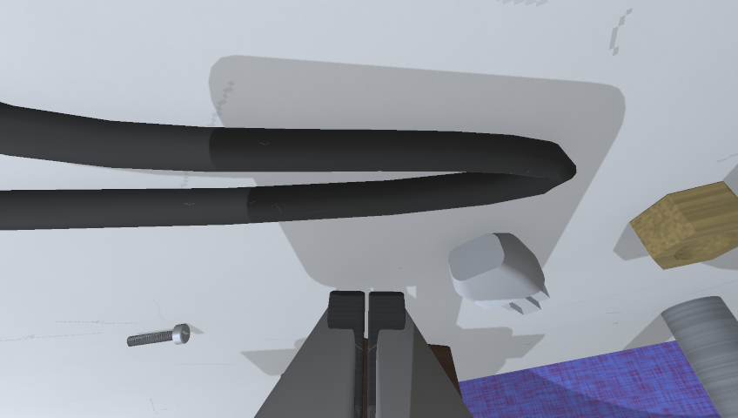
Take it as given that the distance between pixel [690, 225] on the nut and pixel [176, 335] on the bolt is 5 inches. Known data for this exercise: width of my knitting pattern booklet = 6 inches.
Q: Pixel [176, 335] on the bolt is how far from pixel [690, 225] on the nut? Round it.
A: 5 inches.
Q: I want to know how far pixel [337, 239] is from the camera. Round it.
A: Around 3 inches.
